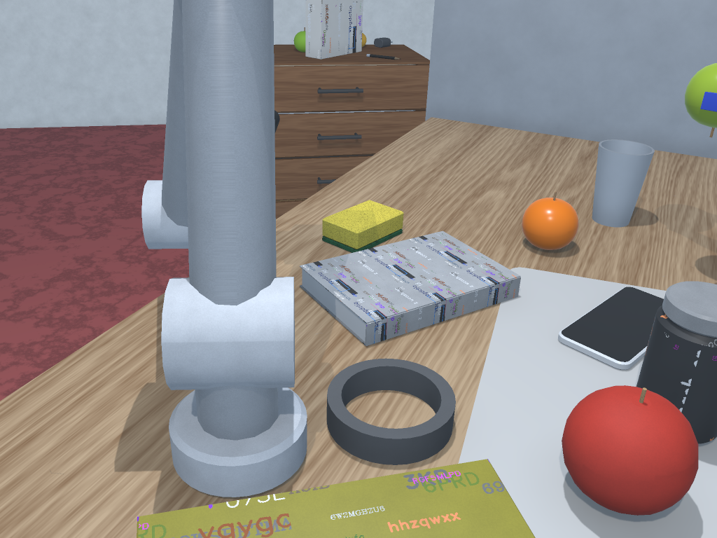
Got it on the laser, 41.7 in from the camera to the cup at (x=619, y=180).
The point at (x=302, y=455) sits 23.3 in from the camera.
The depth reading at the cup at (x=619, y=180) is 41.7 in.
